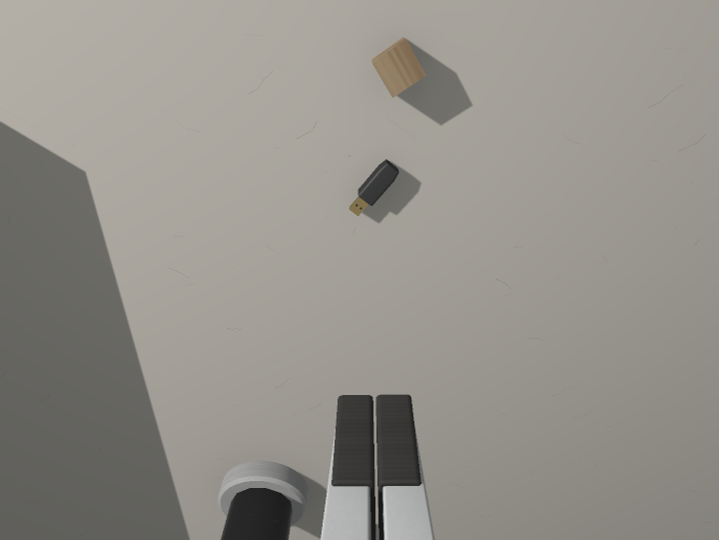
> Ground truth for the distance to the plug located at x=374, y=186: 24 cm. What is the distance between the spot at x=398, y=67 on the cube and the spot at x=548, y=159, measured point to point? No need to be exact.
10 cm
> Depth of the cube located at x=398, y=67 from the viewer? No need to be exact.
20 cm
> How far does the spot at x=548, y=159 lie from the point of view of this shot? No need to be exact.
24 cm
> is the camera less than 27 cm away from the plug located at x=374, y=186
yes
